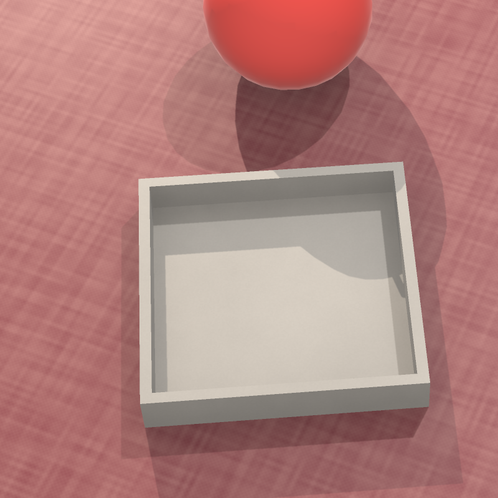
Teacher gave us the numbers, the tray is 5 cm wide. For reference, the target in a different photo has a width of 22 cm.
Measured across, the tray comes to 5 cm.
